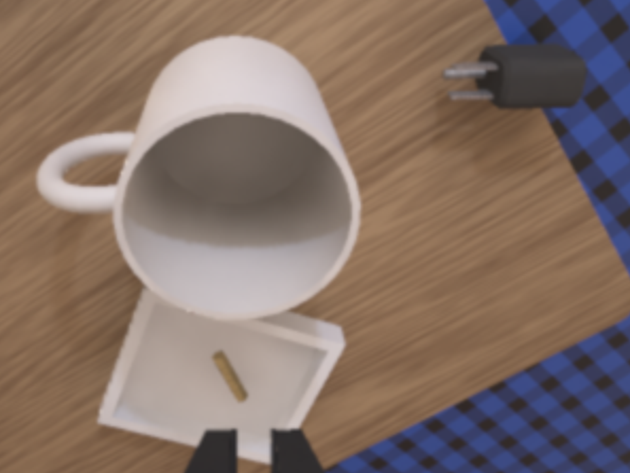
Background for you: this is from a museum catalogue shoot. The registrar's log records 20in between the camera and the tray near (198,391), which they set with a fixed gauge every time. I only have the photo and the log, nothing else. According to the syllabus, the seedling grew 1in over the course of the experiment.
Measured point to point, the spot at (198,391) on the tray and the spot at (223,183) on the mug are 7in apart.
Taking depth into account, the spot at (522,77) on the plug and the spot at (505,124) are 3in apart.
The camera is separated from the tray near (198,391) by 20in.
